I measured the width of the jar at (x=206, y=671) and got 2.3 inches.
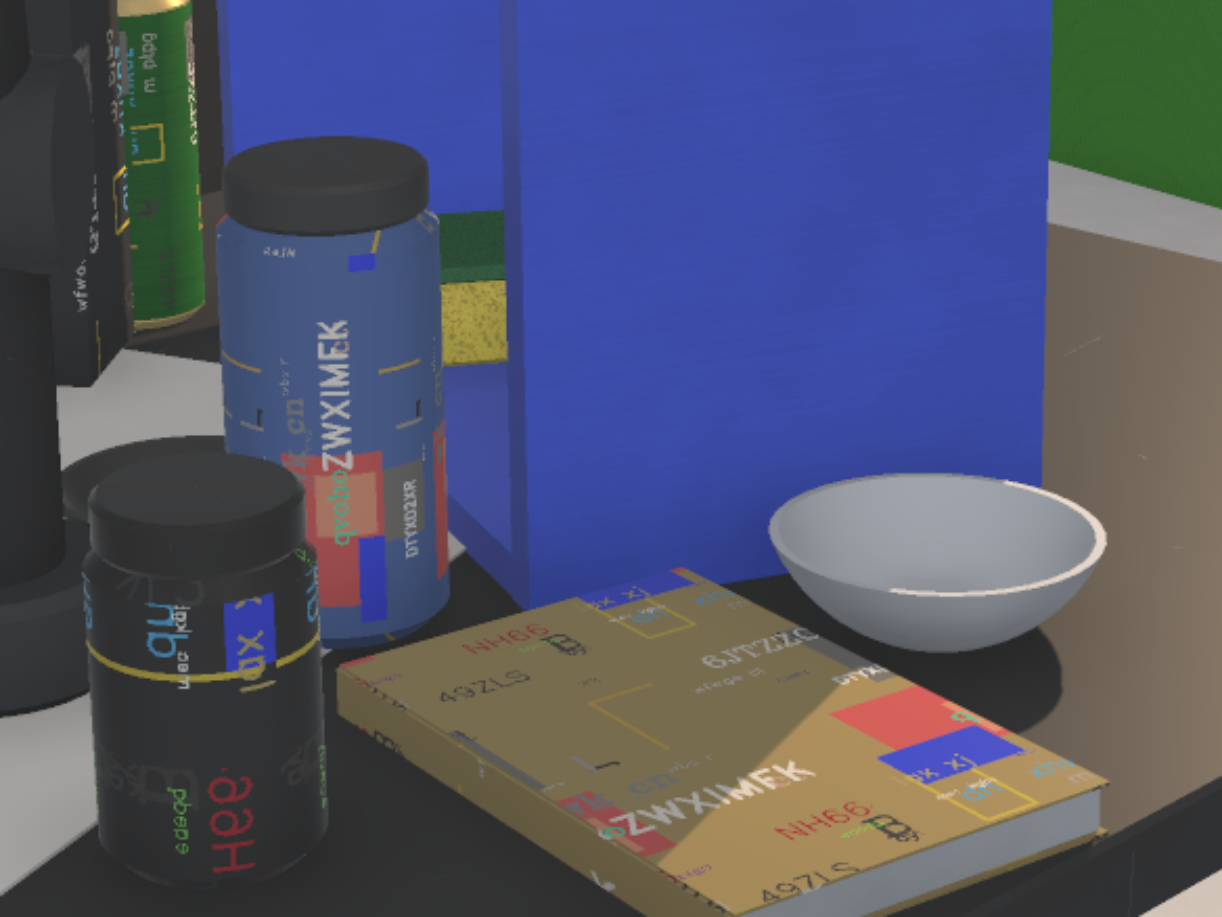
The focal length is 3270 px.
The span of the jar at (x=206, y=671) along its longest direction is 4.3 inches.
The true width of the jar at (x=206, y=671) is 2.3 inches.
